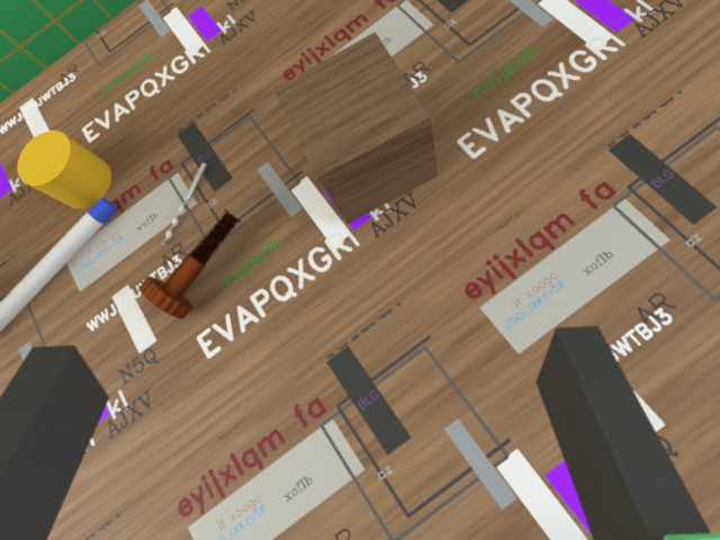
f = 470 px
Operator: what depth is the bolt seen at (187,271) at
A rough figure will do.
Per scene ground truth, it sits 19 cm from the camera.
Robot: You said it's 19 cm.
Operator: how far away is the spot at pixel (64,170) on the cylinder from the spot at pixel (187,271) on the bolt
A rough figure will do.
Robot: 8 cm
